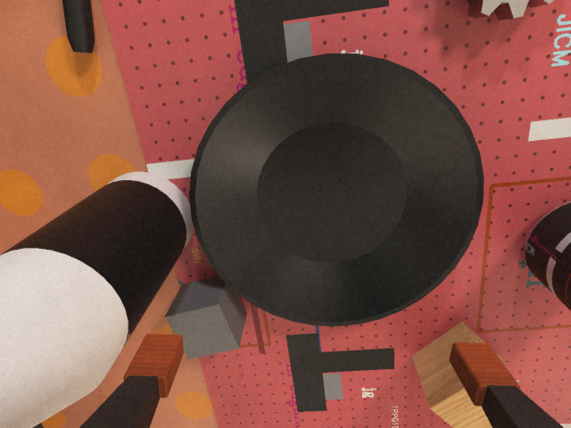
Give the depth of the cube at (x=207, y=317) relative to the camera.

approximately 0.204 m

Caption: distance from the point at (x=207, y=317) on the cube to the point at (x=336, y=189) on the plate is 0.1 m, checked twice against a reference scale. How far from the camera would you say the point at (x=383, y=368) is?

approximately 0.259 m

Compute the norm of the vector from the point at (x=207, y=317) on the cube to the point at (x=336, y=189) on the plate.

0.1 m

